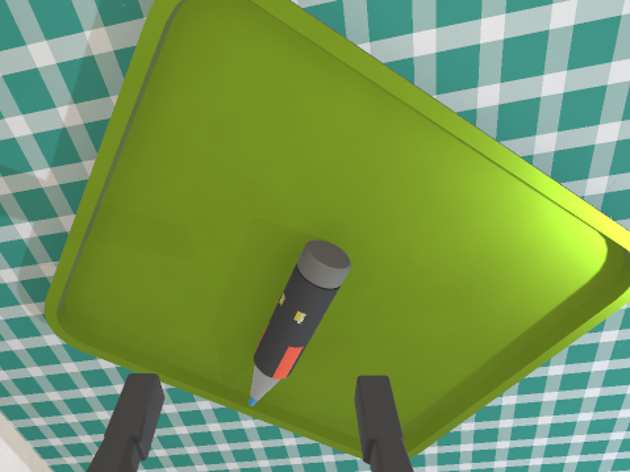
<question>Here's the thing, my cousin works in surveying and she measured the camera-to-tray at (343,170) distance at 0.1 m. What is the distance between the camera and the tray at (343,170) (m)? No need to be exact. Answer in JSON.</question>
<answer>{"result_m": 0.1}</answer>
